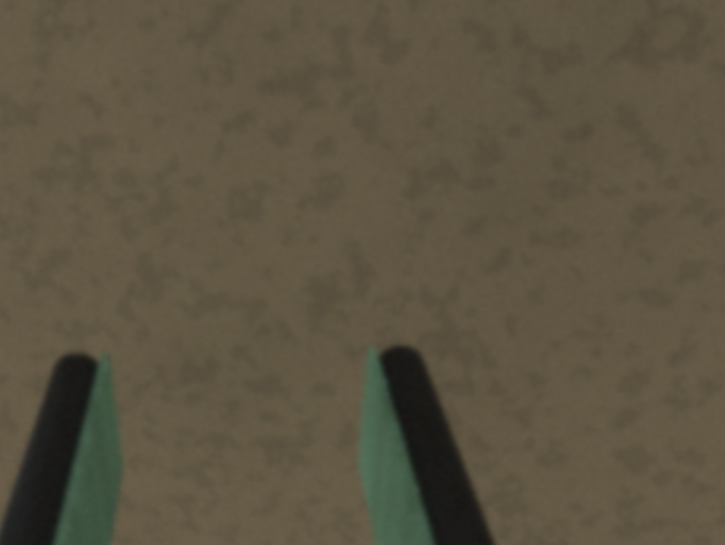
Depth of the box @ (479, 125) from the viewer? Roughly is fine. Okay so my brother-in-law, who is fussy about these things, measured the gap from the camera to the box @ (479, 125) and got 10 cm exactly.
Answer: 10 cm.
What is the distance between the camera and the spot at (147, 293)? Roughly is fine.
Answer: 12 cm.
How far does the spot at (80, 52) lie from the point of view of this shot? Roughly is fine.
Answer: 10 cm.
